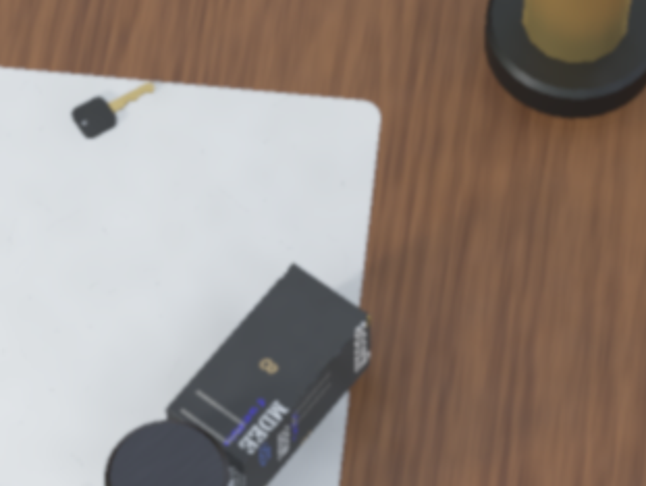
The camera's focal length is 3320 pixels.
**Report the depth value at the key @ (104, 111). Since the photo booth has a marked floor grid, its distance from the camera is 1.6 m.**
1.6 m.

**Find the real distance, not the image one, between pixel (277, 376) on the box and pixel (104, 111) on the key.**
0.2 m.

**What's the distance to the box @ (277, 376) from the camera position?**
1.5 m.

